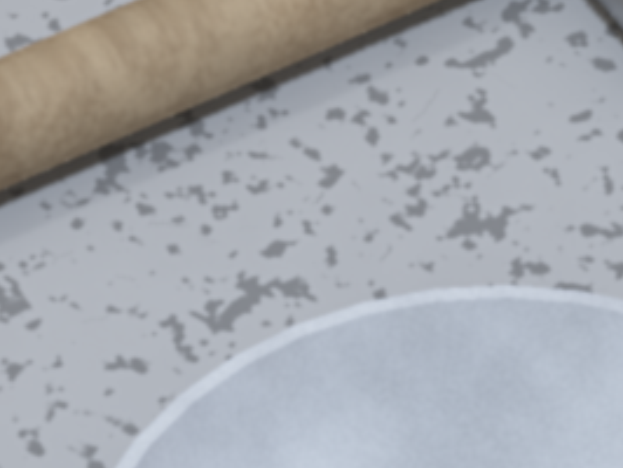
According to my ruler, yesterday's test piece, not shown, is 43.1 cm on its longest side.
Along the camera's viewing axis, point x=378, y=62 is 112.7 cm out.
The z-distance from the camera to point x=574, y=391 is 103.2 cm.
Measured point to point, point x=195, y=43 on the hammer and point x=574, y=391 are 12.1 cm apart.
